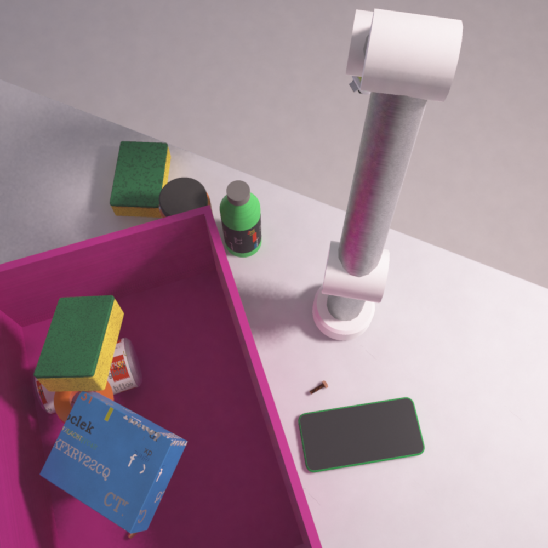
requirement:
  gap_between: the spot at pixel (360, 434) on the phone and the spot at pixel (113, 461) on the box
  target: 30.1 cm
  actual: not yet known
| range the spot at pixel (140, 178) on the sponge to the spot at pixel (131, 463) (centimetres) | 43.6 |
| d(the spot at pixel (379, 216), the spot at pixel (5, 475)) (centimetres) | 47.4 |
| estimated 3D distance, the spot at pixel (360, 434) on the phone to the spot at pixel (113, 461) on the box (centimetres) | 31.6 |
